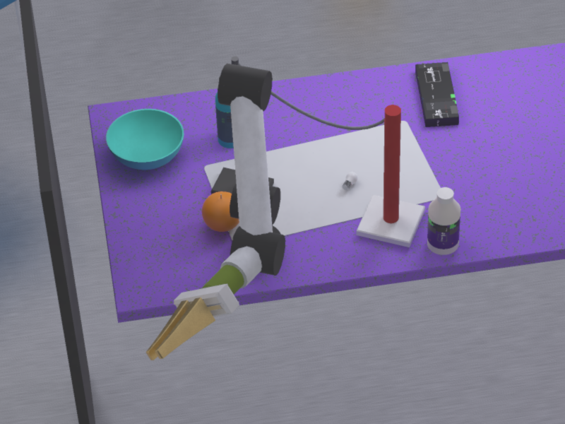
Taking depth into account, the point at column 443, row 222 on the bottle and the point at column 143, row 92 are 1.79 m apart.
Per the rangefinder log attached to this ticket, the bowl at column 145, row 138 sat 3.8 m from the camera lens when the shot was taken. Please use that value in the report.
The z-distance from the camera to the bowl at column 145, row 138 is 3.8 m.
